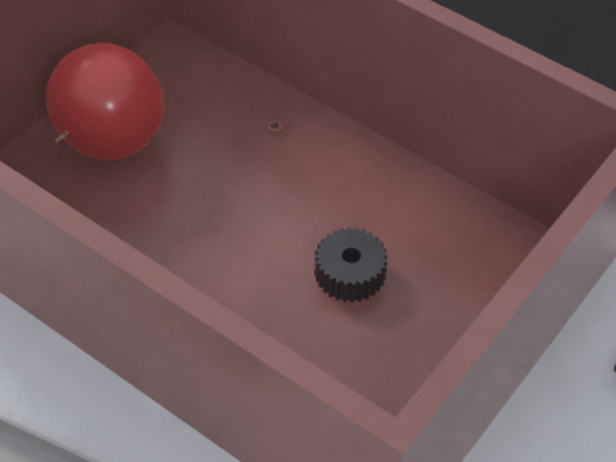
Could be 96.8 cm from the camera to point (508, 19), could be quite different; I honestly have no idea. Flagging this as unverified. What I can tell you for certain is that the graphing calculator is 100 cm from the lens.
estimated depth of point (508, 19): 118.6 cm
